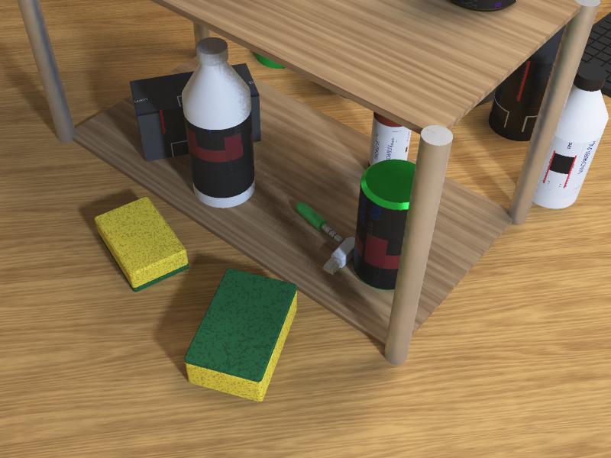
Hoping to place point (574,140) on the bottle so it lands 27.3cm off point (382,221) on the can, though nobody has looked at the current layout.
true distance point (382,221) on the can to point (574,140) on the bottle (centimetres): 24.2
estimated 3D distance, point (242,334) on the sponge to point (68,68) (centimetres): 53.5
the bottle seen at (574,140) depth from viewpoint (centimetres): 74.9
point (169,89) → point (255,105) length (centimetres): 10
